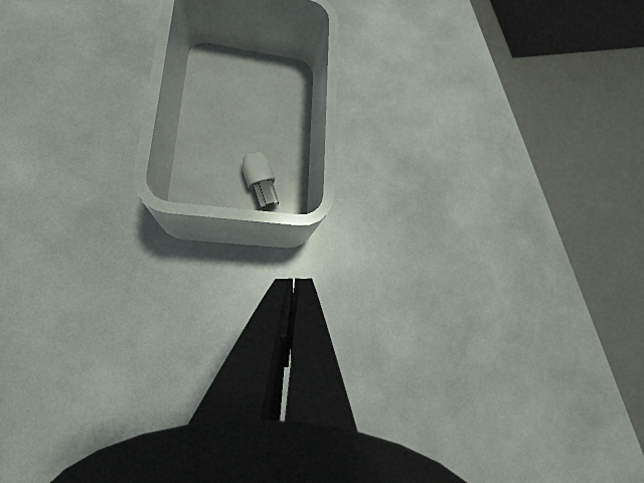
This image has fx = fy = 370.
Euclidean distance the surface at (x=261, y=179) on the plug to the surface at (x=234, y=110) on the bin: 57mm
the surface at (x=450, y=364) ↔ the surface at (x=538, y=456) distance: 81mm
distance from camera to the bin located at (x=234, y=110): 241mm
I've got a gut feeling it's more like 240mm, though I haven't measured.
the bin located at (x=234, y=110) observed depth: 241mm
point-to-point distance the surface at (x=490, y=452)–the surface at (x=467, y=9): 341mm
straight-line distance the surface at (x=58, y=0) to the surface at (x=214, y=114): 124mm
